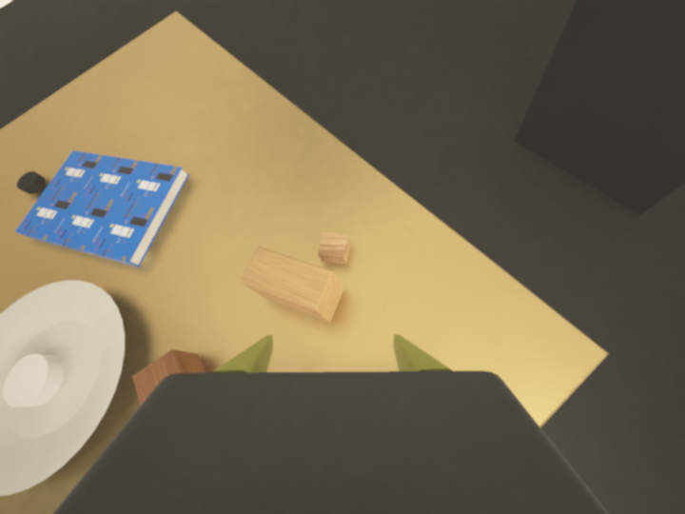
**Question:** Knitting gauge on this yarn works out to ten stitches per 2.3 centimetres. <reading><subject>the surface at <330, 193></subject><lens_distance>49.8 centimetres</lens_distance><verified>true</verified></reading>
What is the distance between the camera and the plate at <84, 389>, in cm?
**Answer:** That's 43.8 centimetres.

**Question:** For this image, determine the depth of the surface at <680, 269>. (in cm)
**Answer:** 142 centimetres.

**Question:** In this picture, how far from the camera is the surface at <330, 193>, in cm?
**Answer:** Depth: 49.8 centimetres.

